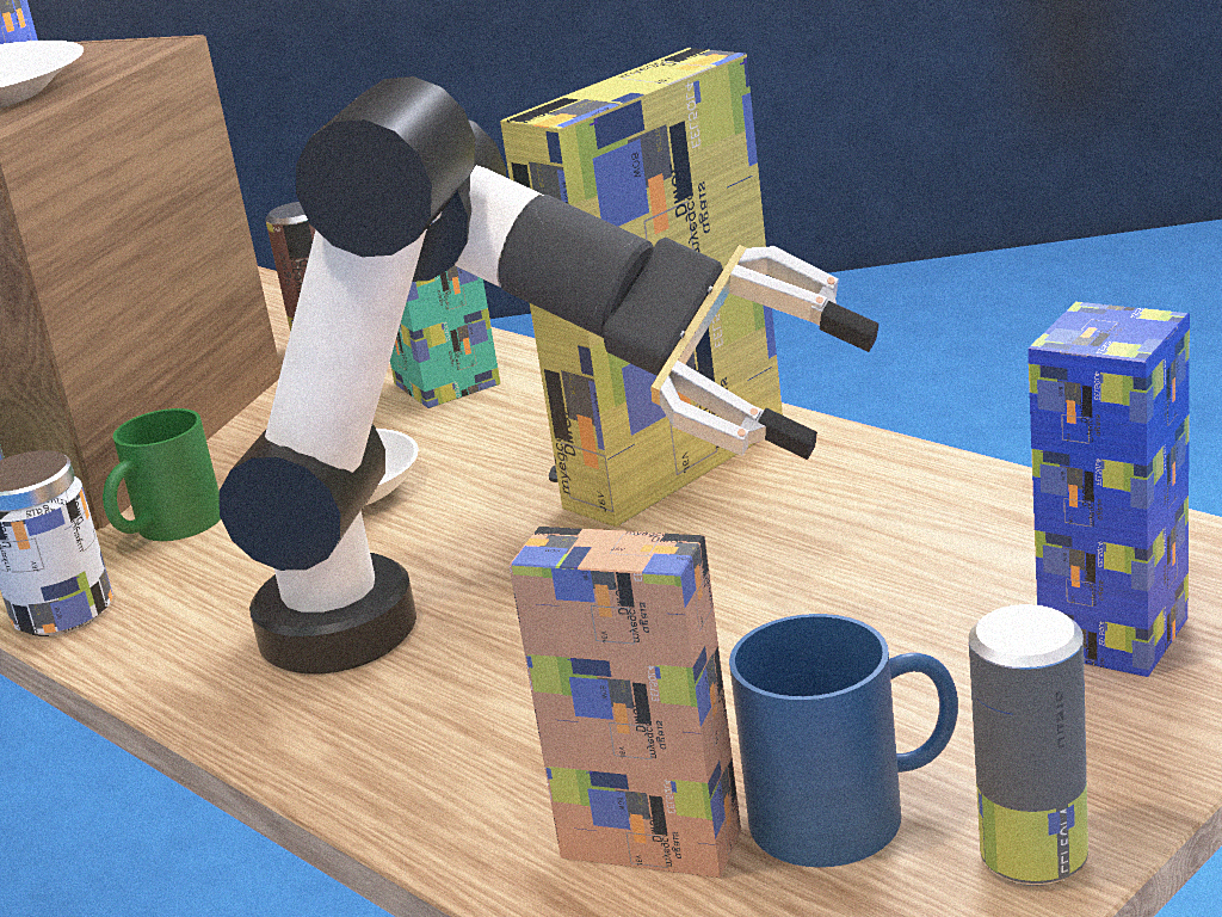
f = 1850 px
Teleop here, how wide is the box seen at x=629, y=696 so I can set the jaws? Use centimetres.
Maybe 9.6 centimetres.
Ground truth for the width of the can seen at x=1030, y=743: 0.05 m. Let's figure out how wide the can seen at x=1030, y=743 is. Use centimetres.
5 centimetres
